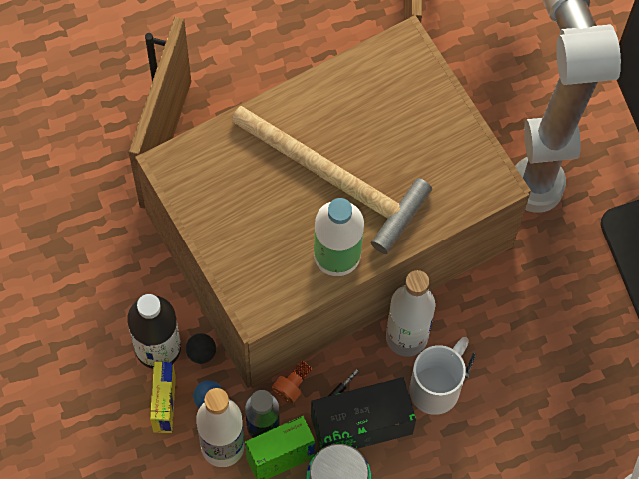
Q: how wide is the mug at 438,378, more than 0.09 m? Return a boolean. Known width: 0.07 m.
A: False
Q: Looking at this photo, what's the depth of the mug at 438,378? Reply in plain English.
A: It's 2.5 m away.
